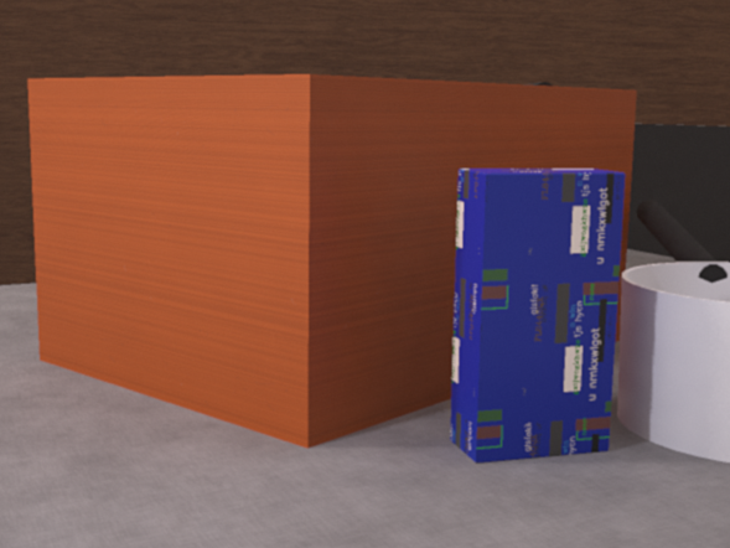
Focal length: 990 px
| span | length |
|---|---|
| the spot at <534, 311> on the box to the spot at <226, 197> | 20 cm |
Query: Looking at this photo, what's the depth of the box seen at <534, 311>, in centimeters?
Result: 56 cm
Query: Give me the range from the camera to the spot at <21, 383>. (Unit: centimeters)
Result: 72 cm
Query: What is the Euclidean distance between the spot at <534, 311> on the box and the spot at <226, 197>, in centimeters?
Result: 20 cm
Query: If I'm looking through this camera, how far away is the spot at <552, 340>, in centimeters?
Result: 57 cm
